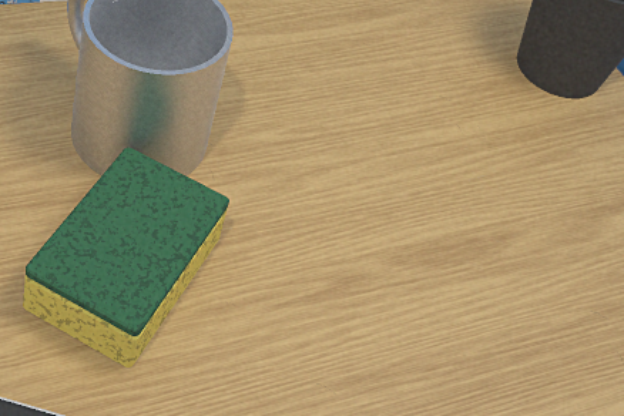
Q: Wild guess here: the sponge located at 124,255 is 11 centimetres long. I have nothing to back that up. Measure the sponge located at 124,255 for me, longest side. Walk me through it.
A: Depth: about 54.3 cm
Edges: (68, 333), (177, 171)
Size in the image = sqrt((177 - 68)^2 + (333 - 171)^2) = 195 px
Focal length: about 1100 px
Real size = depth * size in the image / focal length = 54.3 * 195 / 1100 = 9.6 cm
